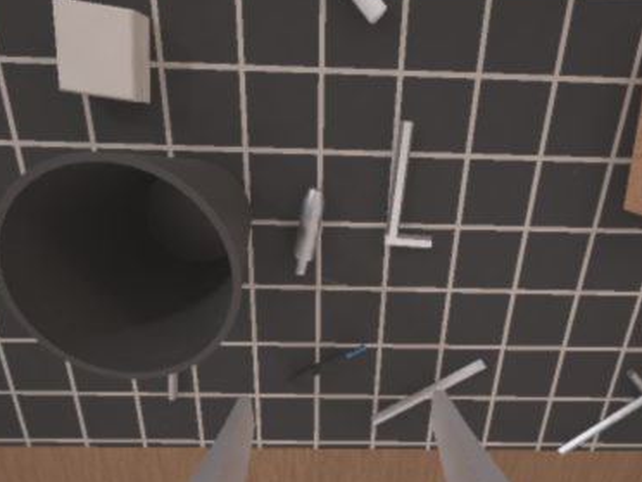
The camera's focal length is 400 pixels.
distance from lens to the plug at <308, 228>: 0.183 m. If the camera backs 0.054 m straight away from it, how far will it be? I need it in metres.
It works out to 0.237 m.
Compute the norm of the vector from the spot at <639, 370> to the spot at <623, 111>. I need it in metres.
0.143 m
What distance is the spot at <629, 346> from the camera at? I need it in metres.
0.209 m.
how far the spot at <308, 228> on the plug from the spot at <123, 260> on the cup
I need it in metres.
It comes to 0.078 m.
